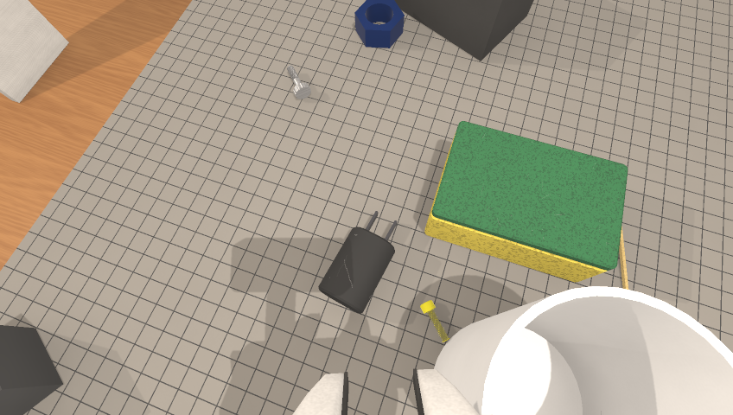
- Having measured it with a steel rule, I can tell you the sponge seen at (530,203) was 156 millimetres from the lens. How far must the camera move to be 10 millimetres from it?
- 146 millimetres
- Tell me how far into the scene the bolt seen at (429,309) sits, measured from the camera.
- 166 millimetres
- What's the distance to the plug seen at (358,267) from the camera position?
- 160 millimetres
